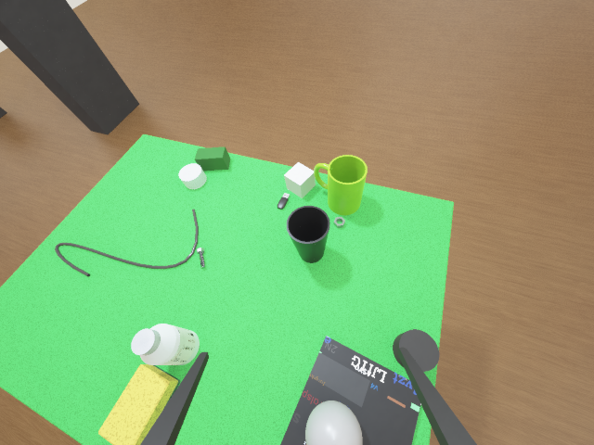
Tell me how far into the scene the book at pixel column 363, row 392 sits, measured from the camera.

Approximately 341 millimetres

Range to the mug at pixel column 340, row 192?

Approximately 436 millimetres

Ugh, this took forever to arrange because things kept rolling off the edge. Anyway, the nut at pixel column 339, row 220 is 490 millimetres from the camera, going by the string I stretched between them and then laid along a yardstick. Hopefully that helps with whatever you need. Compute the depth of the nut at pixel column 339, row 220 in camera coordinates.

490 millimetres

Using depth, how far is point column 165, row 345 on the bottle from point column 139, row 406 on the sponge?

Approximately 99 millimetres

